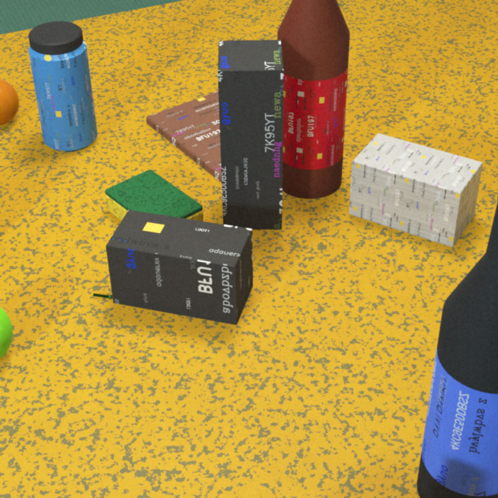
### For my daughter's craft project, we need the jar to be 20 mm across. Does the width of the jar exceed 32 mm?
yes

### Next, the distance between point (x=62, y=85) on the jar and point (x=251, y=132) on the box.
approx. 271 mm

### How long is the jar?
approx. 154 mm

